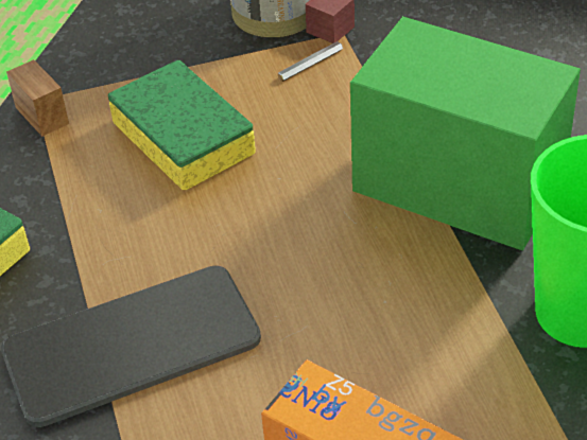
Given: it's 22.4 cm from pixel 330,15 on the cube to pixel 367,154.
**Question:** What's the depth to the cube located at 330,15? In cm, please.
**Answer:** 124.6 cm.

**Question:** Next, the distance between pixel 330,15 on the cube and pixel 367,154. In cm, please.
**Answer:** 22.4 cm.

